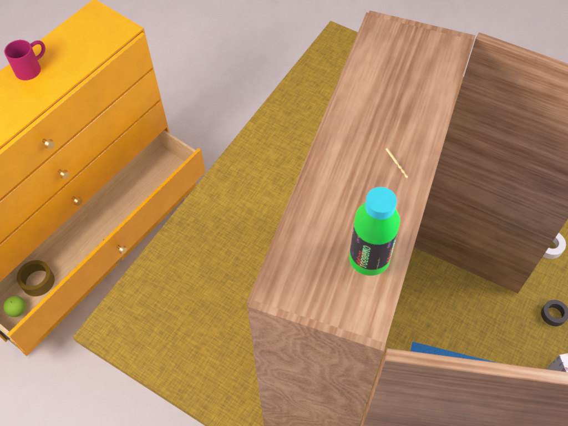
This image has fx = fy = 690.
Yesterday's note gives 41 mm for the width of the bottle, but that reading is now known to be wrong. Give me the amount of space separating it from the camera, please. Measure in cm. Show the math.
True size ~ 4.5 cm
Opposite edges: (353, 225), (396, 236)
Size in the image = sqrt((396 - 353)**2 + (236 - 225)**2) = 44 px
Depth = focal length * true size / size in the image = 690 * 4.5 / 44 = 70.6 cm
